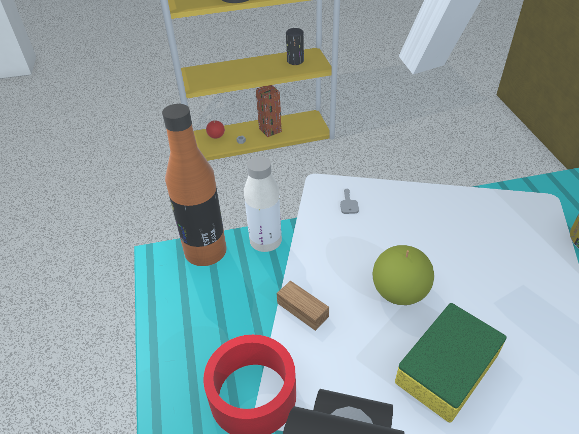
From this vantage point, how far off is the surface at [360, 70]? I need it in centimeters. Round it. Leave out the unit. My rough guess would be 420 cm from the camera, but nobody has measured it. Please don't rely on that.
257
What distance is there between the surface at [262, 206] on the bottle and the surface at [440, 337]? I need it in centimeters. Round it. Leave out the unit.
27
